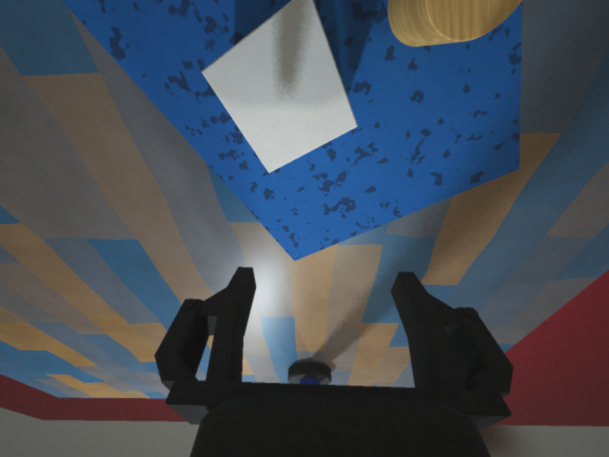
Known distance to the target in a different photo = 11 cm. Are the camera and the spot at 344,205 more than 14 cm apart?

Yes

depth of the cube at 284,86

10 cm

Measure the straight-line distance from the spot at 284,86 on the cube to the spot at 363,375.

55 cm

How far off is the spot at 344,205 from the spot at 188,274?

21 cm

